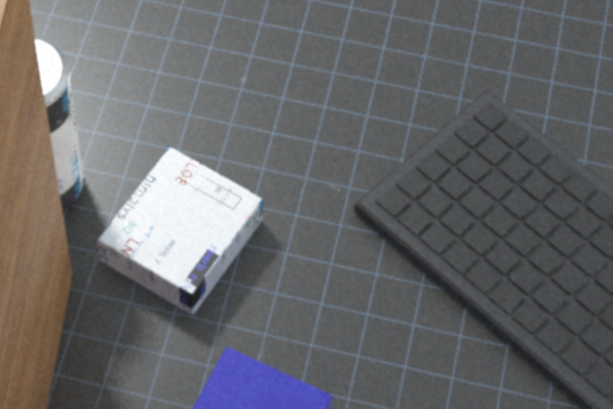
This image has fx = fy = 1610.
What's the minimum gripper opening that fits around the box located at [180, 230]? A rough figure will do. Width-wise, the box located at [180, 230] comes in at 0.08 meters.
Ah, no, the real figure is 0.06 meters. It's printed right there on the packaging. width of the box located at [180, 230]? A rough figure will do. Measured across, the box located at [180, 230] comes to 0.06 meters.
